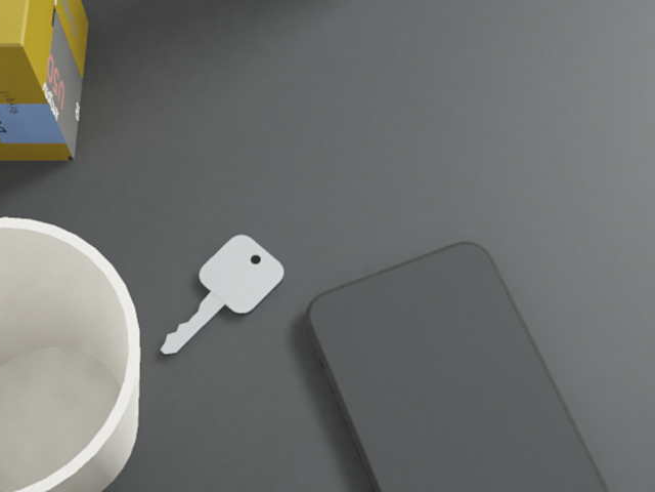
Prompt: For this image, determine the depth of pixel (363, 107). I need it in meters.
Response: roughly 0.423 metres

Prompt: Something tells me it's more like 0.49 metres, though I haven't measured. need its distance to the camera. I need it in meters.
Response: roughly 0.423 metres

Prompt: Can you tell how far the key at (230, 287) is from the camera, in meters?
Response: roughly 0.389 metres

